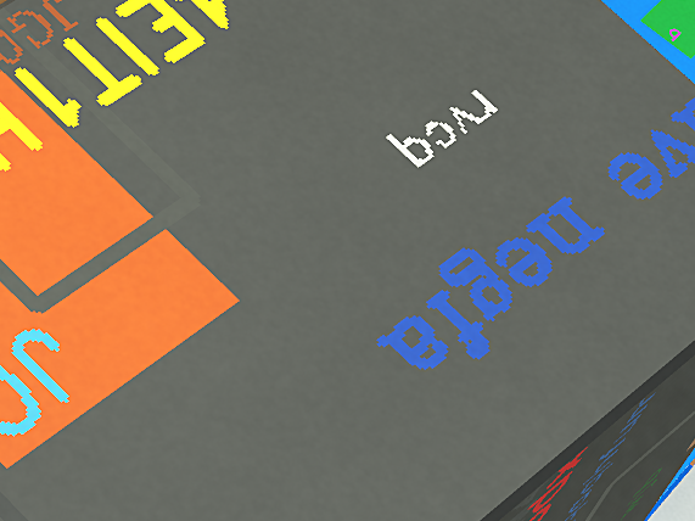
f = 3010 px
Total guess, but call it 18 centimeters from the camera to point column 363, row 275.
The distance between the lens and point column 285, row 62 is 25.1 centimeters.
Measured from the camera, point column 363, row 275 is 24.1 centimeters away.
